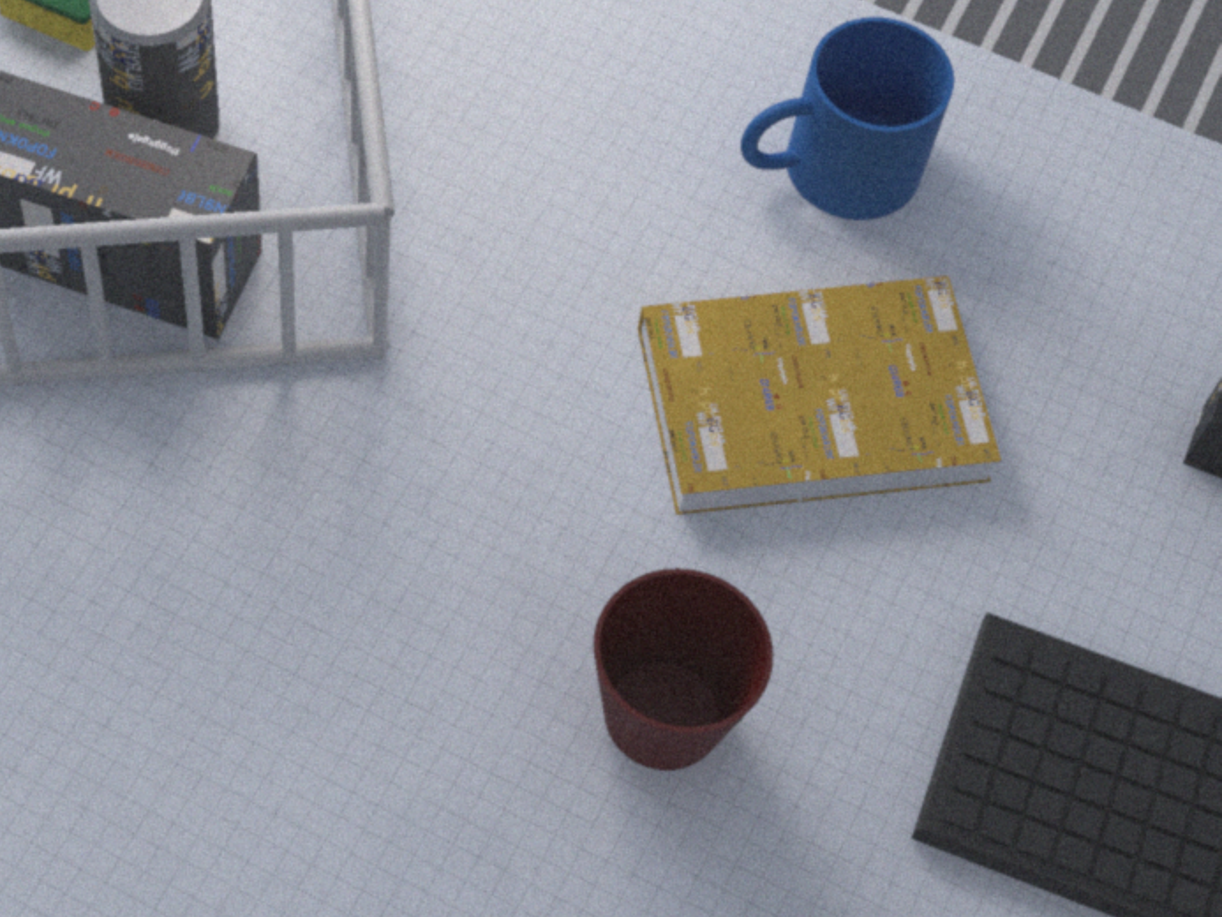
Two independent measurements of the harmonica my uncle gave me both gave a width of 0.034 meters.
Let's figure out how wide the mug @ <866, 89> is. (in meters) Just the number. 0.08
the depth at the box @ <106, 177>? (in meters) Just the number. 1.28
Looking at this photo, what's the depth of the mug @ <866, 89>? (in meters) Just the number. 1.4
